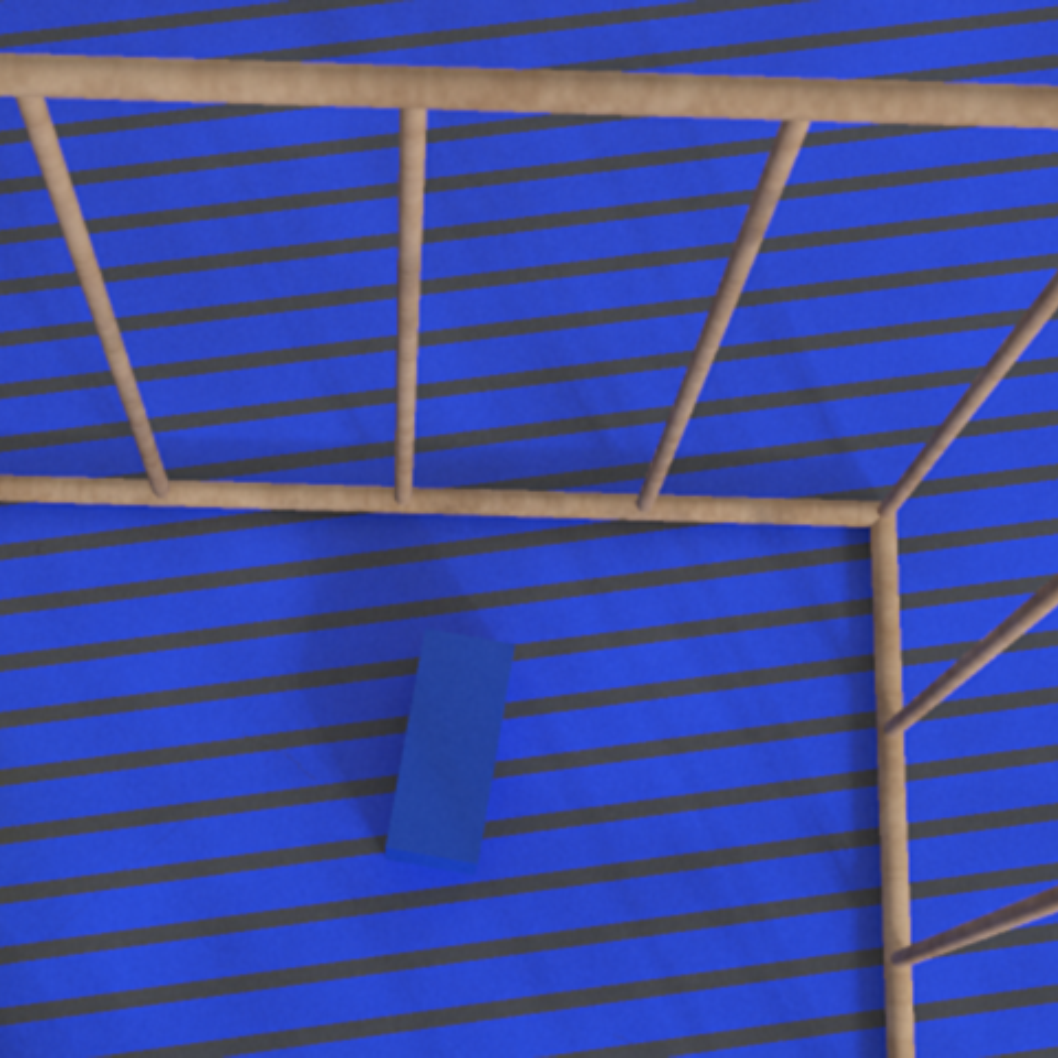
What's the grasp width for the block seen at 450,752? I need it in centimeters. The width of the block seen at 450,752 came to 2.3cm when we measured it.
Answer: 2.3
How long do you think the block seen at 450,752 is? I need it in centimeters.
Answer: 5.8
